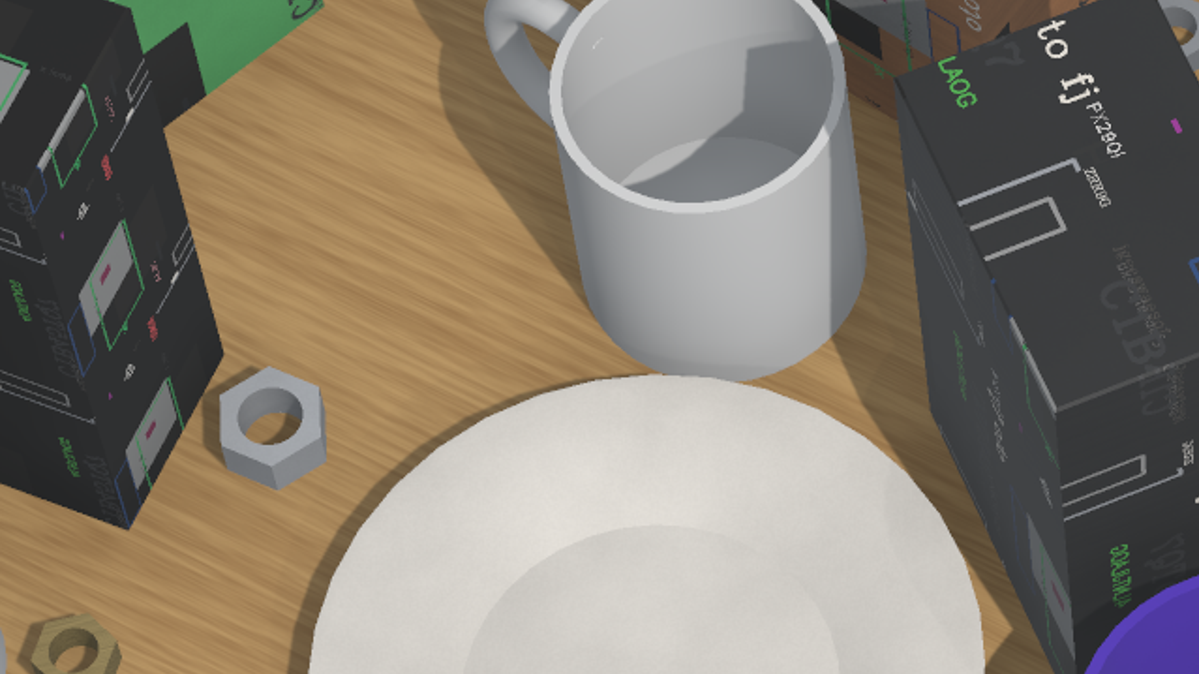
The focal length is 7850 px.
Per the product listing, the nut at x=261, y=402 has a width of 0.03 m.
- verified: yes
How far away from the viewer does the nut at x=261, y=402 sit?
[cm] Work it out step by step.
Actual size ≈ 3.0 cm, as given
Endpoints: (222, 428), (325, 428)
Size in pixels = 325 − 222 = 103 px
Depth = focal length × actual size ÷ size in pixels = 7850 × 3.0 ÷ 103 = 228.6 cm
